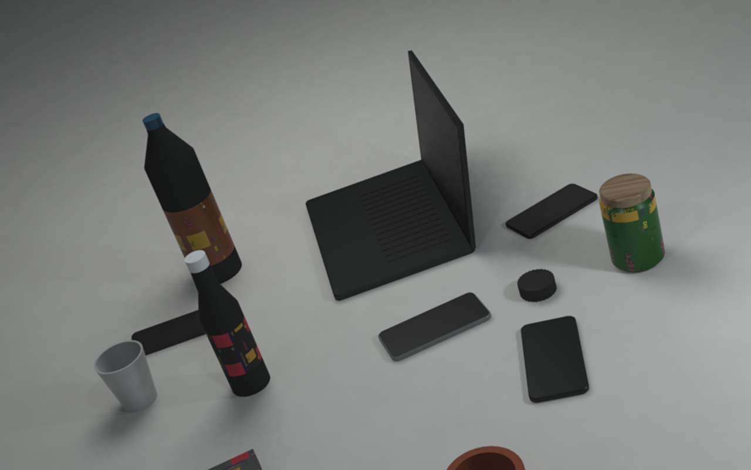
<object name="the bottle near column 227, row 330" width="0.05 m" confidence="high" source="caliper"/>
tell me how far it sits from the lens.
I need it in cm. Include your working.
Real size = 5.0 cm (your figure)
Edge pixels: (204, 331), (243, 314)
Size in pixels = √((243 - 204)² + (331 - 314)²) = 43 px
Focal length ≈ 1080 px
Distance = focal length × real size / size in pixels = 1080 × 5.0 / 43 = 125.6 cm
